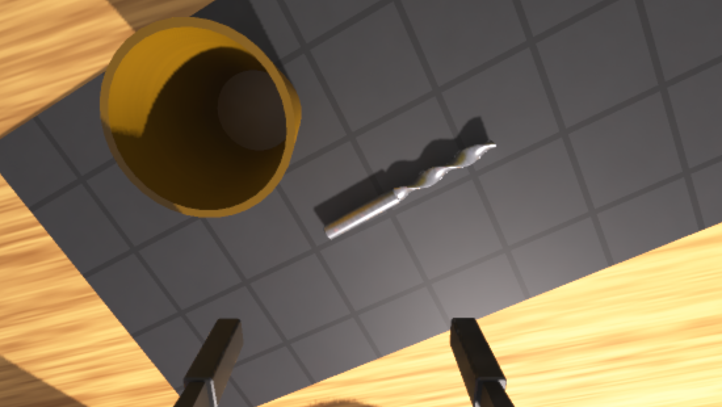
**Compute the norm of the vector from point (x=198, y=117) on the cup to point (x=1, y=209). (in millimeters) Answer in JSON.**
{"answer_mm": 158}

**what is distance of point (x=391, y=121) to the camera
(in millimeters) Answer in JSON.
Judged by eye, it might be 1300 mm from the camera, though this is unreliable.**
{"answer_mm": 197}

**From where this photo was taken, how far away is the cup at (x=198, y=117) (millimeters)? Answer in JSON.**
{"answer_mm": 174}

